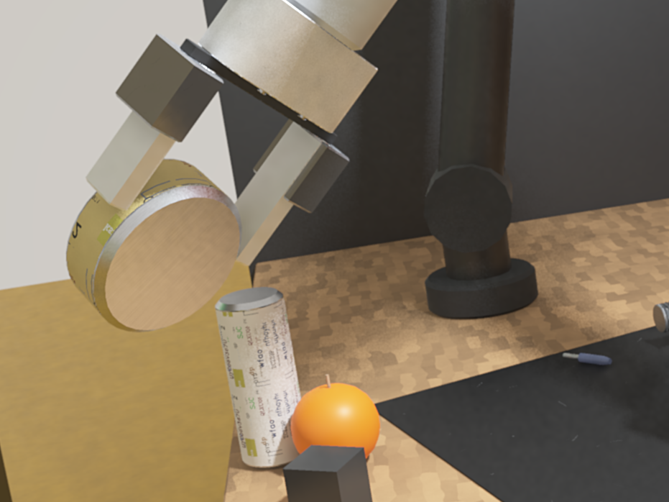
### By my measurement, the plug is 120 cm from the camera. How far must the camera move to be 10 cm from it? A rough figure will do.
110 cm

